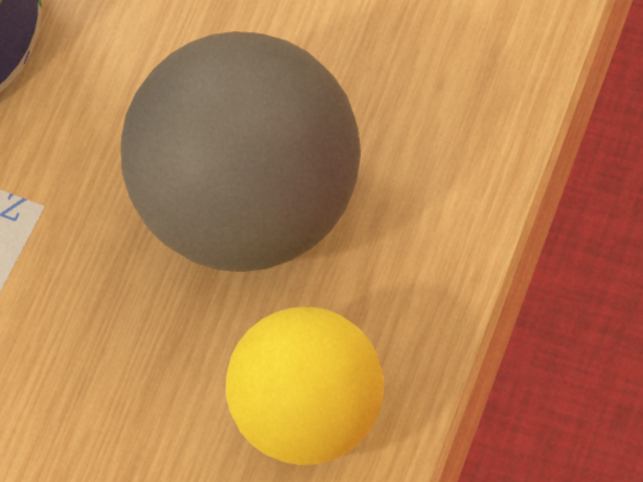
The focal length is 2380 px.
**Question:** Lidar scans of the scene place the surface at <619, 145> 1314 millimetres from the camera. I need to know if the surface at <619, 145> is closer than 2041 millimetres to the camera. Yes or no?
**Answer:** yes

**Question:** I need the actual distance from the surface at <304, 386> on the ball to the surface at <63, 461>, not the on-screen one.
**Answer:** around 66 millimetres

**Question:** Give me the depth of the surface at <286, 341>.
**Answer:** around 485 millimetres

